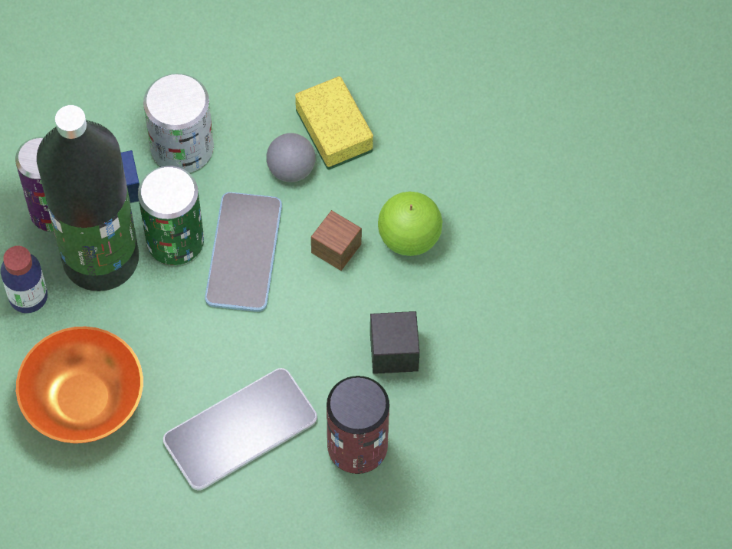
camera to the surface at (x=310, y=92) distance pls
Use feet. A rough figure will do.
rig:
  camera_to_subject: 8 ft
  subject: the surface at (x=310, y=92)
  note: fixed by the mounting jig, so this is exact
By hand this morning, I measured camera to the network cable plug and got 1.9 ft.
8
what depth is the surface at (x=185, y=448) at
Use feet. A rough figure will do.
7
